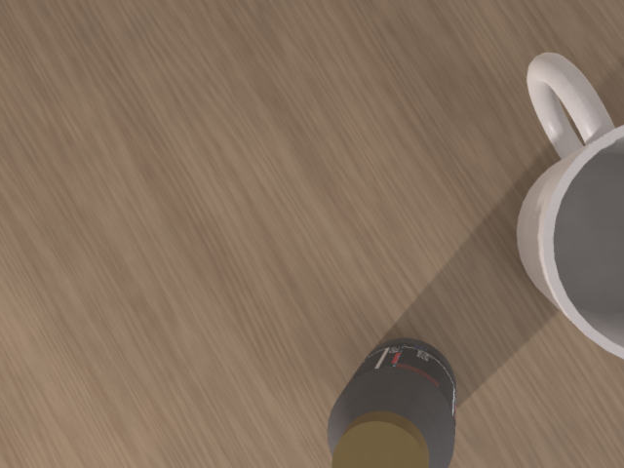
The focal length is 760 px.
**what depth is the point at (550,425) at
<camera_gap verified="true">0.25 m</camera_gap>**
0.25 m.

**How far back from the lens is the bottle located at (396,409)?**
Approx. 0.186 m.

